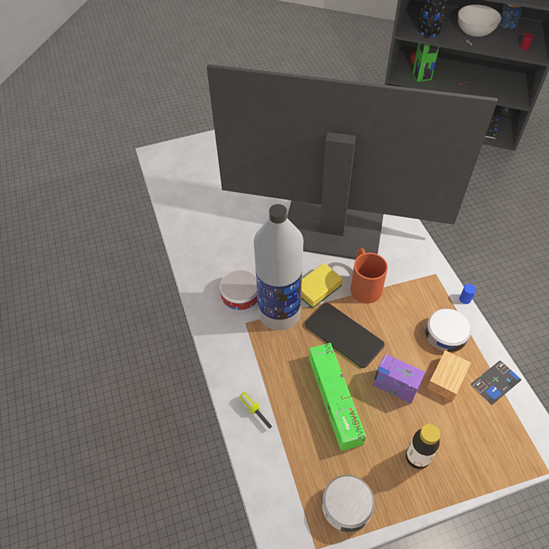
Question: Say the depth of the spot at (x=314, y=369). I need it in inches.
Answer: Close to 44.1 inches.

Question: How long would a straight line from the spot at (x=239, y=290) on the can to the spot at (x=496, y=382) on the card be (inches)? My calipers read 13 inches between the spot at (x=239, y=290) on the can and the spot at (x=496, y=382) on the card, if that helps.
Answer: From what you told me, 13 inches.

